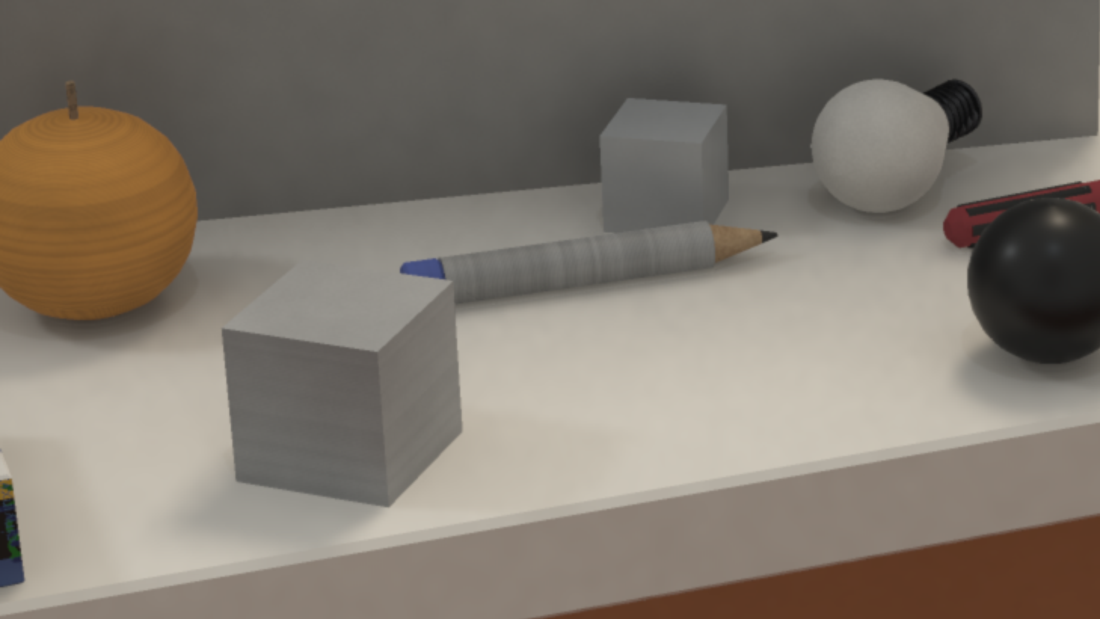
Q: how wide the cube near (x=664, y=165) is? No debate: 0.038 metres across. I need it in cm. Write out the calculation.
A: True span ≈ 3.8 cm, as given
No estimate is needed, so the answer is 3.8 cm.
